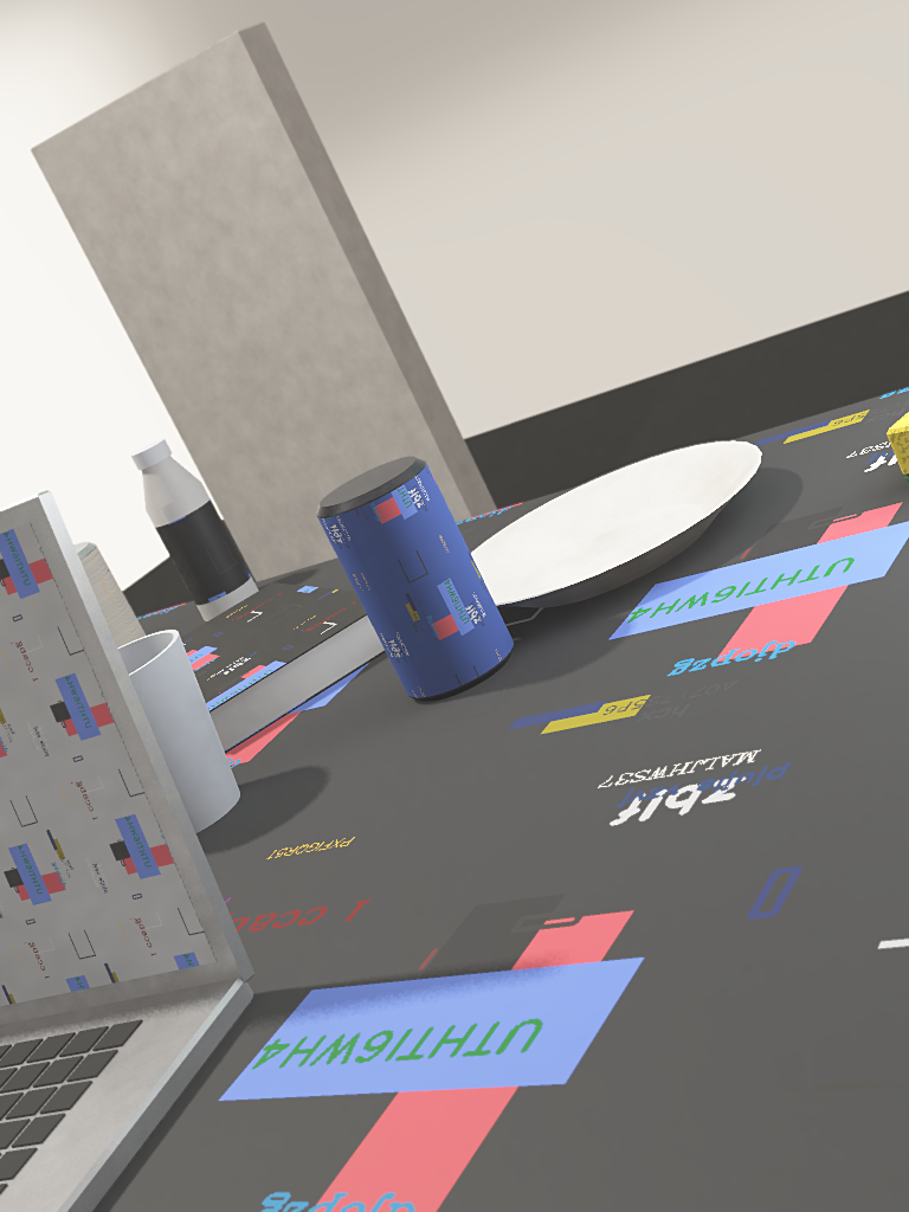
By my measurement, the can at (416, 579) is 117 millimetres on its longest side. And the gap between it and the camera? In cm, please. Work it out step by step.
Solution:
True size = 11.7 cm (given)
Endpoints: (363, 473), (470, 687)
Size in the image = √((470 - 363)² + (687 - 473)²) = 239 px
Focal length ≈ 1750 px
Distance from the camera = focal length · true size / size in the image = 1750 · 11.7 / 239 = 85.7 cm
